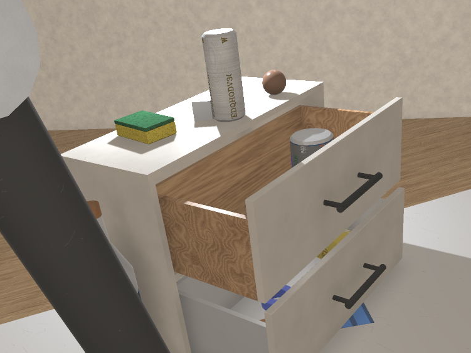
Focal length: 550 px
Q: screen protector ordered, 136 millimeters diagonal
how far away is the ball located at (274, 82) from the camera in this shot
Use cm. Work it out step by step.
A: Physical span ≈ 4.1 cm
Opposite edges: (263, 77), (284, 87)
Apparent span = sqrt((284 - 263)^2 + (87 - 77)^2) = 23 px
Distance = focal length * physical span / apparent span = 550 * 4.1 / 23 = 98.0 cm
